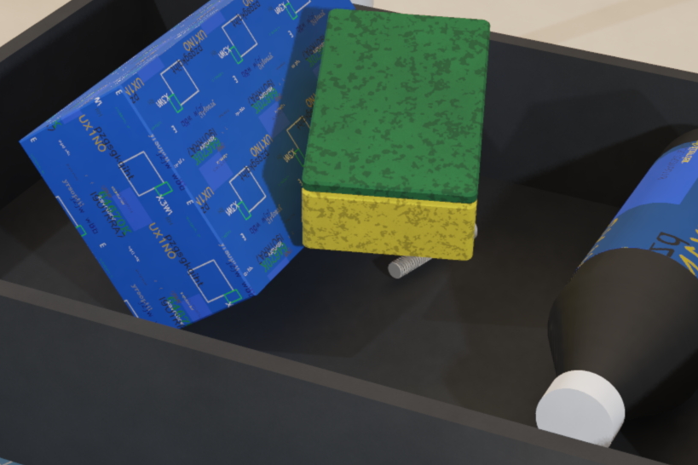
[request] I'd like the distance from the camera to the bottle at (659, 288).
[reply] 30 in
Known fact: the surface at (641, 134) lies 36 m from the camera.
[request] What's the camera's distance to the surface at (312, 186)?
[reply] 31 in
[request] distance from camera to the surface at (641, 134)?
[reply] About 36 in, going by the photo. Is 36 m a typo?
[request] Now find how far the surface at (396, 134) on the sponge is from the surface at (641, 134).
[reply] 6 in
